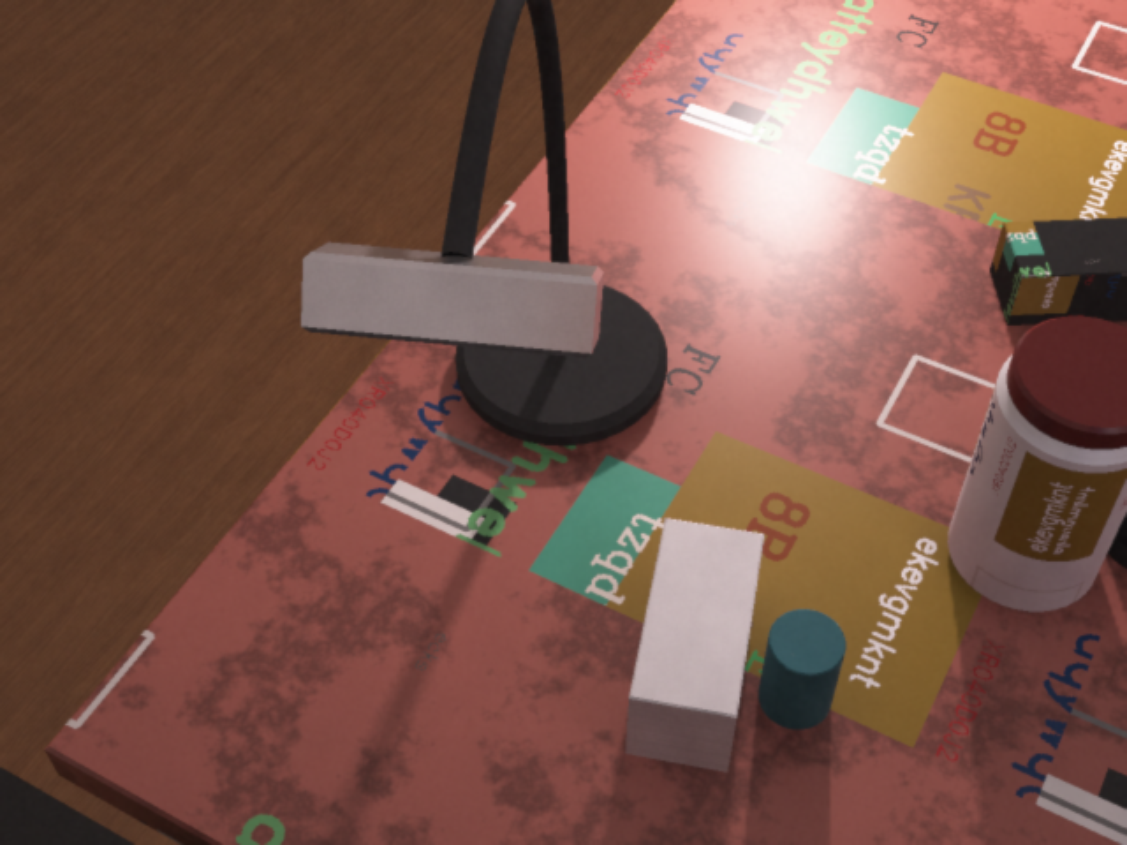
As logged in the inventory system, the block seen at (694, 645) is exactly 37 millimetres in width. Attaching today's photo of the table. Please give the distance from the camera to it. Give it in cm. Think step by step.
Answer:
True span = 3.7 cm (given)
Opposite edges: (641, 635), (745, 653)
Span in the image = sqrt((745 - 641)**2 + (653 - 635)**2) = 106 px
Focal length ~ 1550 px
Depth = focal length * true span / span in the image = 1550 * 3.7 / 106 = 54.1 cm
